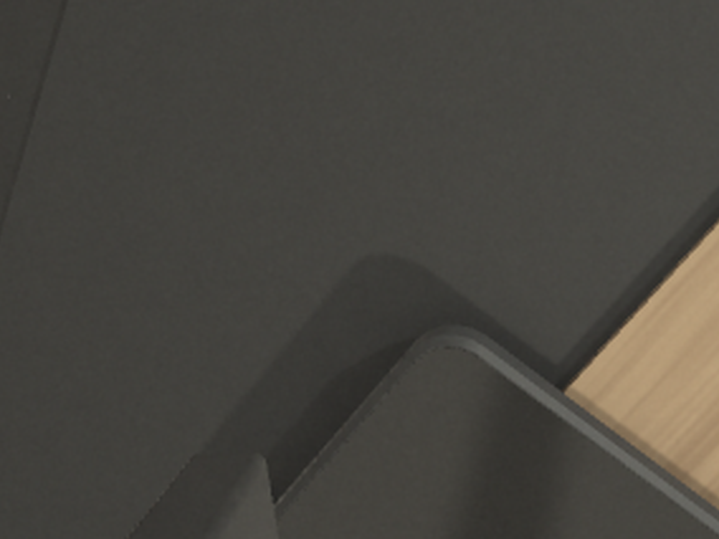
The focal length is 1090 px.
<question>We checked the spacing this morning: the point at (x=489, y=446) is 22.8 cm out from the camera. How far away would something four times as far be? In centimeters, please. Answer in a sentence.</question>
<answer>Going by the figure you gave, it's 91.2 cm.</answer>
